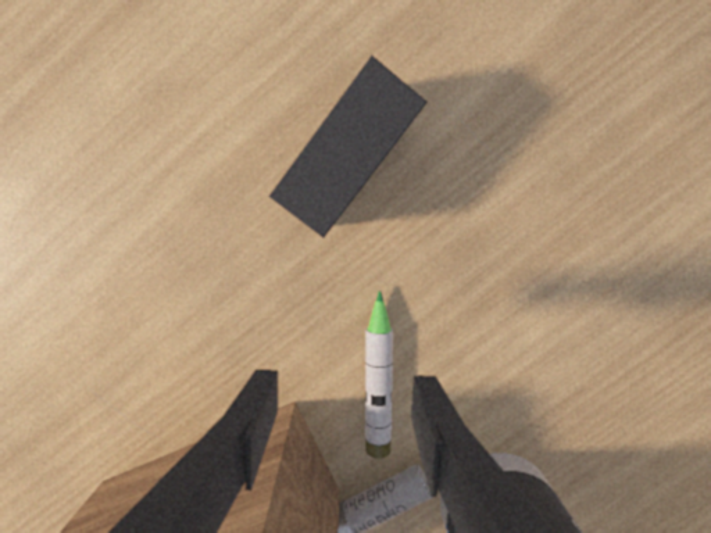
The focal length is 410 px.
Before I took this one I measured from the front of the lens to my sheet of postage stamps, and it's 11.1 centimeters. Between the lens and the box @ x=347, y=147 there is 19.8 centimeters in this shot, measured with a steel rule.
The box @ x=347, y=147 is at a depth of 19.8 centimeters.
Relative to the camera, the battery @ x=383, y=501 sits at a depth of 28.9 centimeters.
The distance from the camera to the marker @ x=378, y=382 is 27.6 centimeters.
